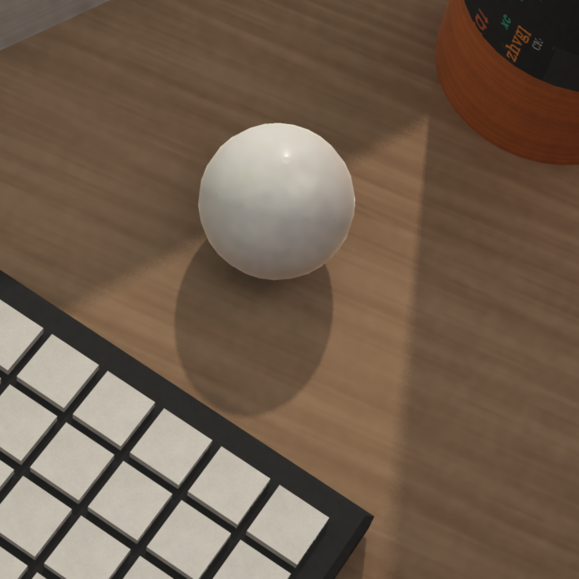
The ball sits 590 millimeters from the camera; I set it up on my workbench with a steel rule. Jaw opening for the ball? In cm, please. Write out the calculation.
Distance from the camera ≈ 59.0 cm (as stated)
Opposite edges: (203, 177), (350, 226)
Size in pixels = √((350 − 203)² + (226 − 177)²) = 155 px
Focal length ≈ 1640 px
Actual size = distance from the camera × size in pixels ÷ focal length = 59.0 × 155 ÷ 1640 = 5.6 cm
